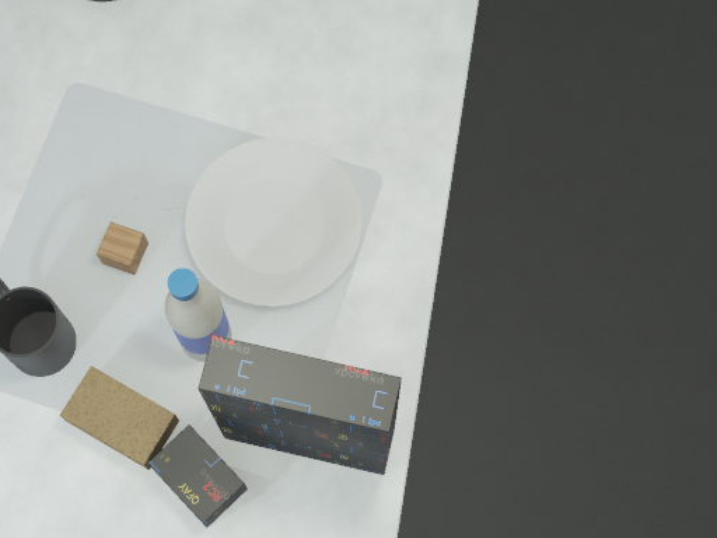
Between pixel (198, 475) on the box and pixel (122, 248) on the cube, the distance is 0.28 m.
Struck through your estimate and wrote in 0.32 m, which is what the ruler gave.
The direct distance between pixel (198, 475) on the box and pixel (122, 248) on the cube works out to 0.32 m.
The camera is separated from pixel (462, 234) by 2.7 m.
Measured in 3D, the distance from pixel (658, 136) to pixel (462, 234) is 0.43 m.
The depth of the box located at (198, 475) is 1.8 m.
